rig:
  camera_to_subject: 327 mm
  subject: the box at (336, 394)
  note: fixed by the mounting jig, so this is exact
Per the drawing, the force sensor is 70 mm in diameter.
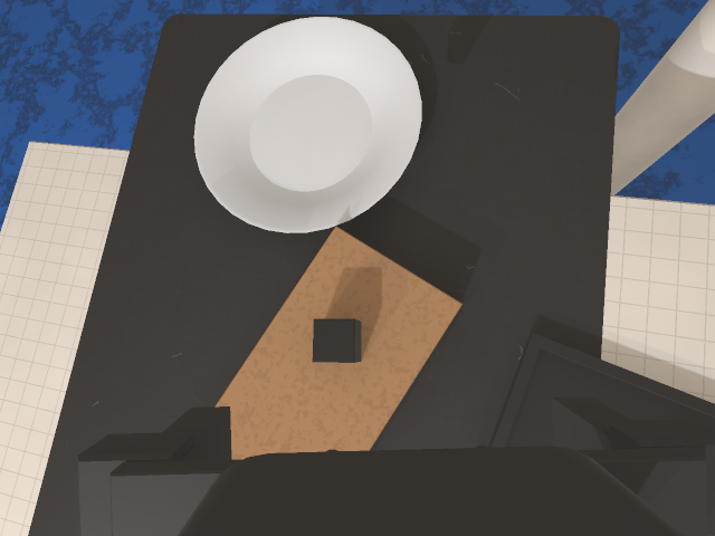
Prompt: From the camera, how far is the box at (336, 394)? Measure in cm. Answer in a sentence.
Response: I'll go with the given 32.7 cm.

